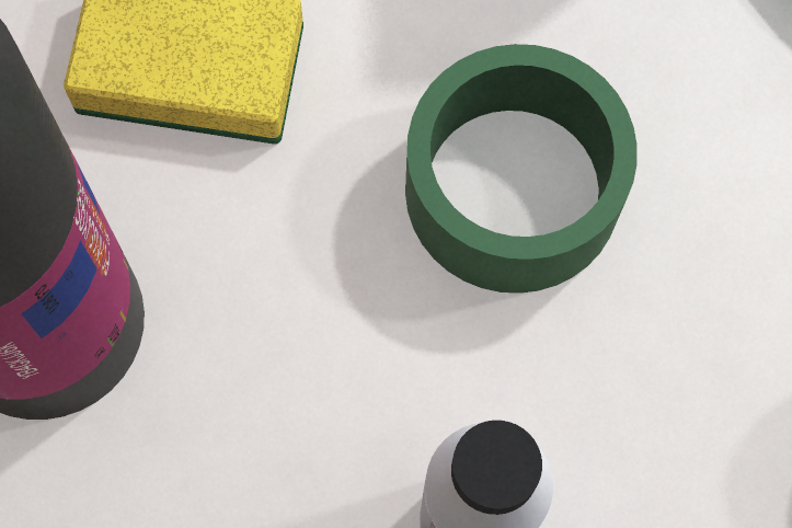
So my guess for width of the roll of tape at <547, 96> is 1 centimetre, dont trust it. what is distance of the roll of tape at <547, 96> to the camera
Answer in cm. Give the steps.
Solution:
Actual size ≈ 9.4 cm
Edges: (410, 125), (621, 210)
Size in the image = √((621 − 410)² + (210 − 125)²) = 227 px
Focal length ≈ 1570 px
Distance from the camera = focal length × actual size / size in the image = 1570 × 9.4 / 227 = 65.0 cm
